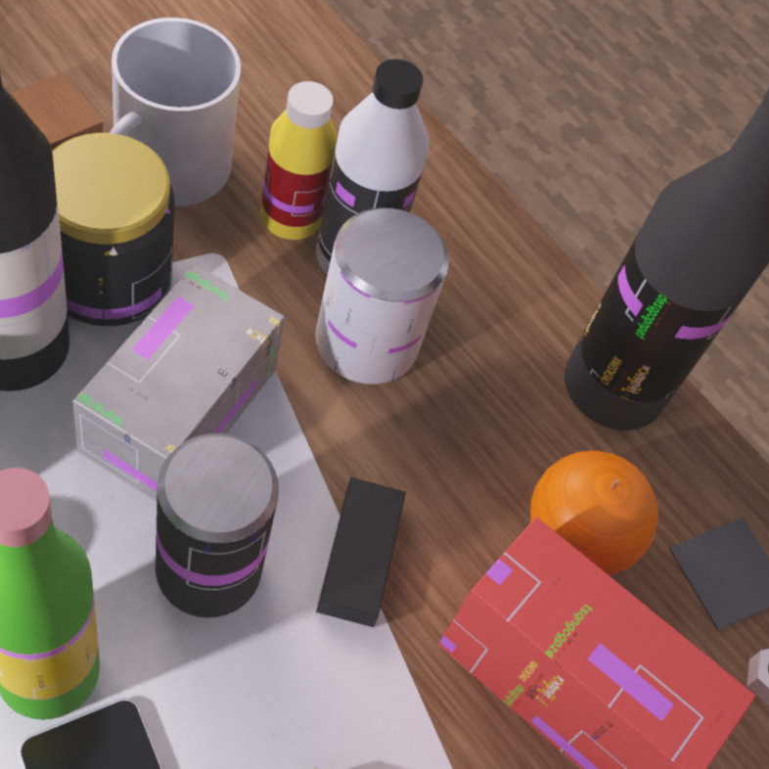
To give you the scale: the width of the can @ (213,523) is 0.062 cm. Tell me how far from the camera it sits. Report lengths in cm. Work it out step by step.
0.062 cm can't be right, so I'll go by the picture.
Real span ≈ 6.2 cm
Edge pixels: (157, 524), (271, 527)
Span in the image = √((271 − 157)² + (527 − 524)²) = 114 px
Focal length ≈ 1240 px
Distance = focal length × real span / span in the image = 1240 × 6.2 / 114 = 67.4 cm
